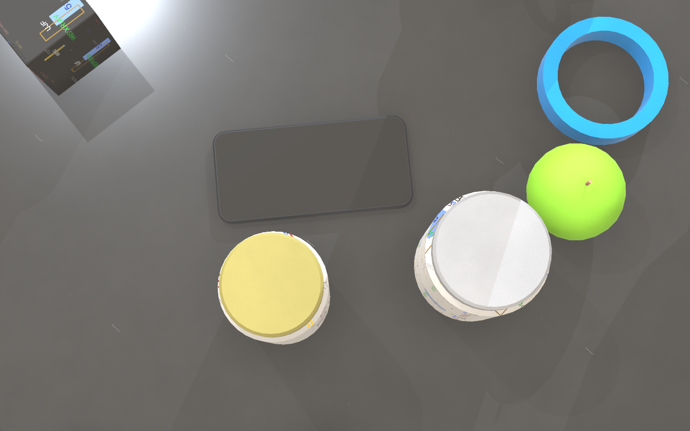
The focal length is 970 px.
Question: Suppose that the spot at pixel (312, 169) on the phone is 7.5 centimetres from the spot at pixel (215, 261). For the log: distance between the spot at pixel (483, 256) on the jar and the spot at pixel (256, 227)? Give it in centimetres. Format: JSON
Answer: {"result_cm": 14.7}

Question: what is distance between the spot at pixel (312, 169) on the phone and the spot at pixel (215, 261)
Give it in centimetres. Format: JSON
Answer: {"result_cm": 7.5}

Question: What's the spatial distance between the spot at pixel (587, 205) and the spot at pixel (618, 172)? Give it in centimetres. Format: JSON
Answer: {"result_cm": 2.7}

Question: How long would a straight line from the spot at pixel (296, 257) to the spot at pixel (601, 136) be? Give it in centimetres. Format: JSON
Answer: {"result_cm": 20.2}

